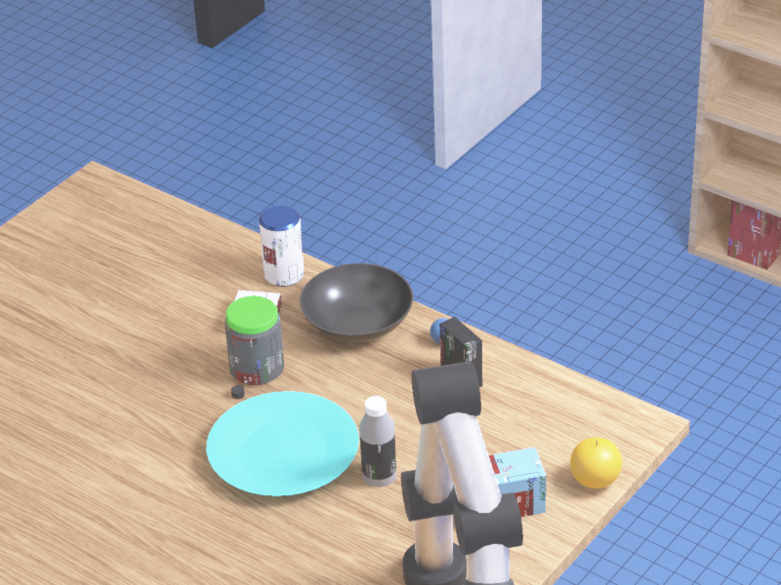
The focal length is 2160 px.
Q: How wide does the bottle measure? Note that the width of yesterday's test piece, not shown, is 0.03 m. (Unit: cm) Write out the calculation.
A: Distance ≈ 311.7 cm
Endpoints: (361, 442), (395, 440)
Span in pixels = √((395 − 361)² + (442 − 440)²) = 34 px
True span = distance × span in pixels ÷ focal length = 311.7 × 34 ÷ 2160 = 4.9 cm
